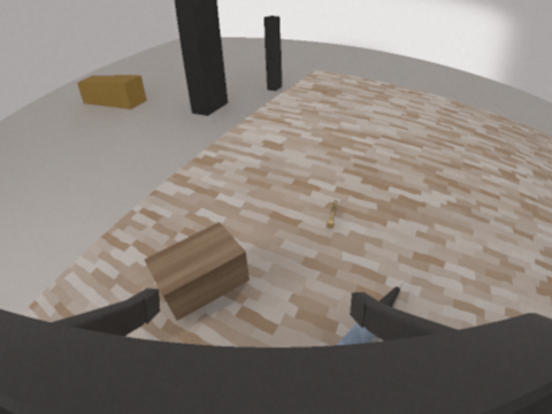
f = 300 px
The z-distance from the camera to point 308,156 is 33.2 centimeters.
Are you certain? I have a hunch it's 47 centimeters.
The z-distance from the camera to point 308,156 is 33.2 centimeters.
